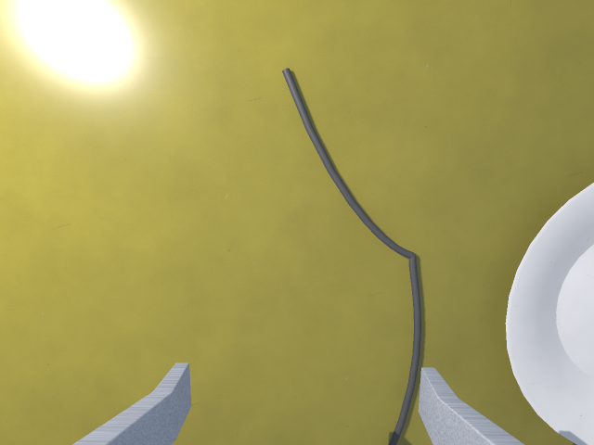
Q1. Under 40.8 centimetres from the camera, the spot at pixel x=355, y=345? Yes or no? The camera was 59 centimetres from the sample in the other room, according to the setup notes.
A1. Yes.

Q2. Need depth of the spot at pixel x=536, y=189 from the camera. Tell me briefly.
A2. Measured from the camera, the spot at pixel x=536, y=189 is 26.5 centimetres away.

